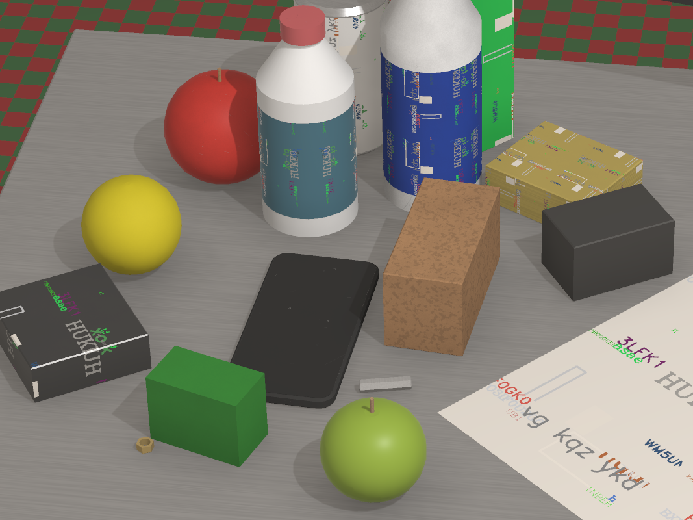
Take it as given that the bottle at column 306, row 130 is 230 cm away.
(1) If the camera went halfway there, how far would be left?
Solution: It works out to 115 cm.
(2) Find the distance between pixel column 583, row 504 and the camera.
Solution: The camera is 209 cm from pixel column 583, row 504.
